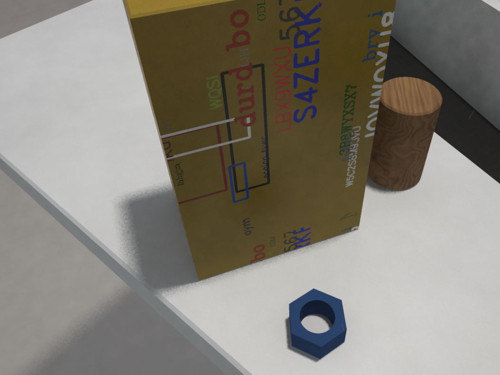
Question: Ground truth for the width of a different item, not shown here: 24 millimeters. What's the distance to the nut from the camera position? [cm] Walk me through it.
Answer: Actual size ≈ 2.6 cm
Edges: (290, 326), (344, 321)
Size in pixels = √((344 − 290)² + (326 − 321)²) = 54 px
Focal length ≈ 470 px
Depth = focal length × actual size ÷ size in pixels = 470 × 2.6 ÷ 54 = 22.6 cm
